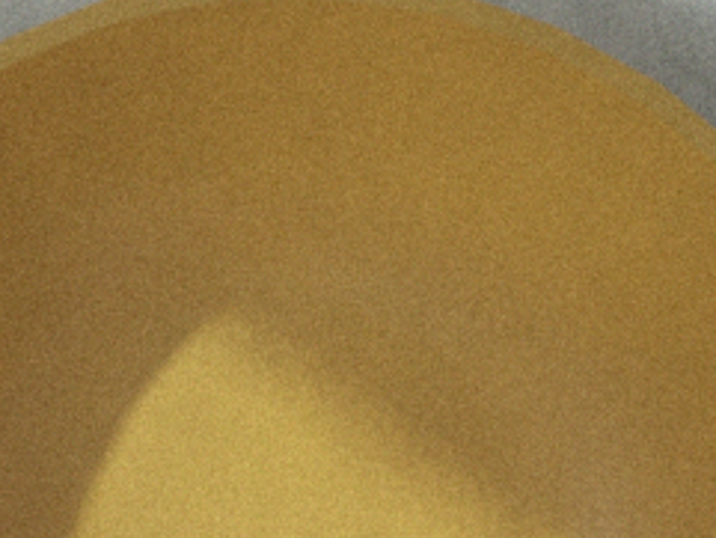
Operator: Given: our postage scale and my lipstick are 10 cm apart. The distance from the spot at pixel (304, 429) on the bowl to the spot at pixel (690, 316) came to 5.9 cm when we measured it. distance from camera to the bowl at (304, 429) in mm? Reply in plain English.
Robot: The camera sees the bowl at (304, 429) at a depth of 186 millimeters.
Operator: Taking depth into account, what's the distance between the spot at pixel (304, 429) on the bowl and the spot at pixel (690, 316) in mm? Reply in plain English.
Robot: Going straight from the spot at pixel (304, 429) on the bowl to the spot at pixel (690, 316) covers 59 millimeters.
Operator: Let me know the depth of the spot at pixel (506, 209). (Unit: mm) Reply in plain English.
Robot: The depth at the spot at pixel (506, 209) is 170 millimeters.
